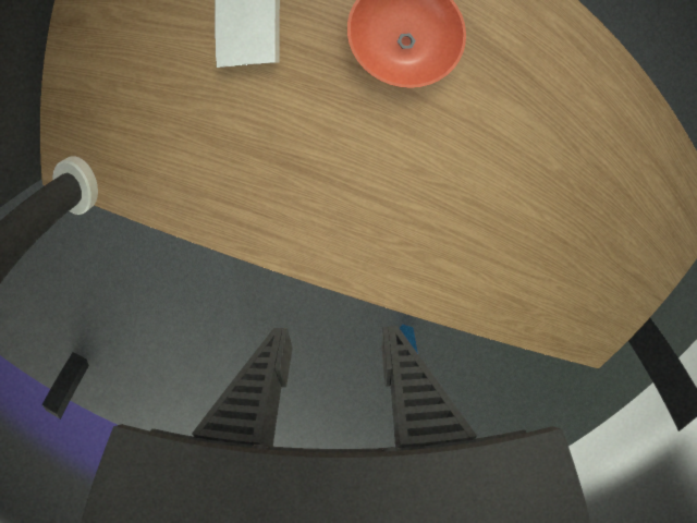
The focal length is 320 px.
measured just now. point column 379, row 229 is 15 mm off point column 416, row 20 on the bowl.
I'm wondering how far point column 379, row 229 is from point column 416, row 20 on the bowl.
15 mm can't be right. It looks like about 255 mm.
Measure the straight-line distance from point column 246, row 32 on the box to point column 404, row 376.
329 mm
